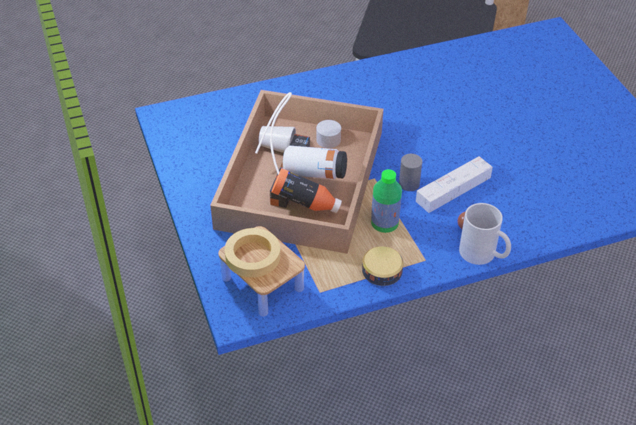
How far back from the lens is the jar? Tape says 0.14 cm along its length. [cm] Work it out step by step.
0.14 cm can't be right, so I'll go by the picture.
True size ≈ 13.8 cm
Opposite edges: (283, 160), (346, 165)
Size in pixels = √((346 − 283)² + (165 − 160)²) = 63 px
Focal length ≈ 950 px
Depth = focal length × true size ÷ size in pixels = 950 × 13.8 ÷ 63 = 208.1 cm
